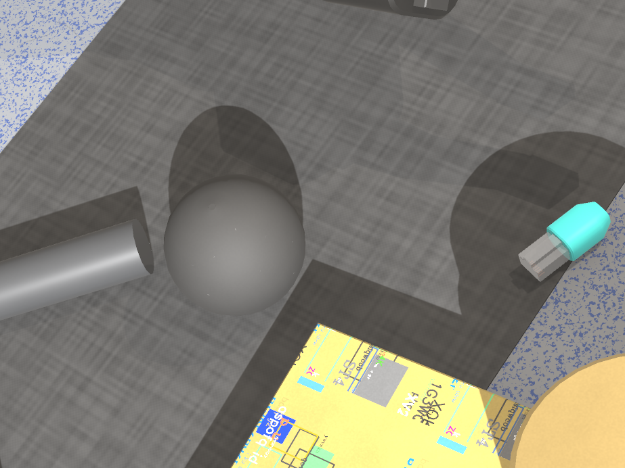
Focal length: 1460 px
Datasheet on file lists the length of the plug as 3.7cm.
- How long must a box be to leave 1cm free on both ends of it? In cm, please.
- 5.7cm
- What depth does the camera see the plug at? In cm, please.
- 55.3cm
